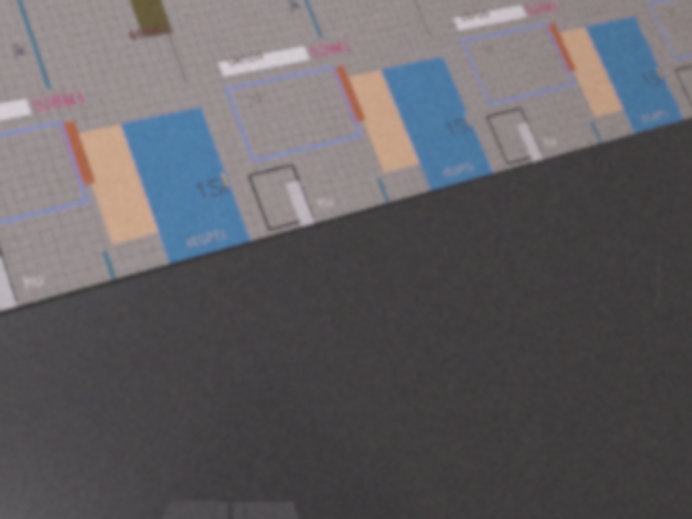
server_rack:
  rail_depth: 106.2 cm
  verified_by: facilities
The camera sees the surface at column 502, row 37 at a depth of 144.2 cm.
